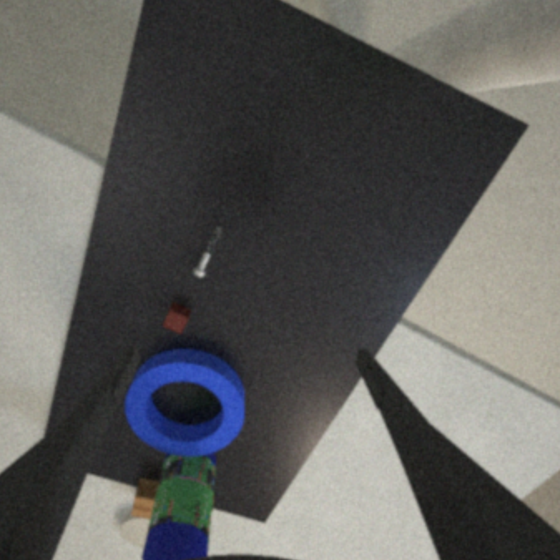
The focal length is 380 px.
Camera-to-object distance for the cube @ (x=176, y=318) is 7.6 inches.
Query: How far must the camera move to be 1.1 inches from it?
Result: 6.5 inches
